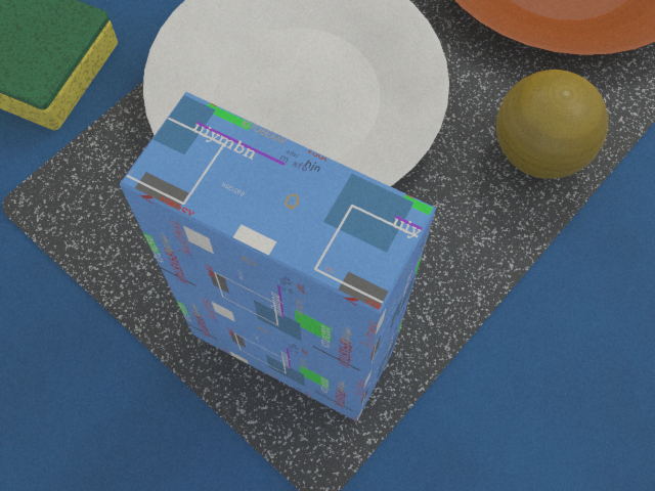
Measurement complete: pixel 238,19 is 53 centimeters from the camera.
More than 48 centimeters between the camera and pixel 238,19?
Yep.
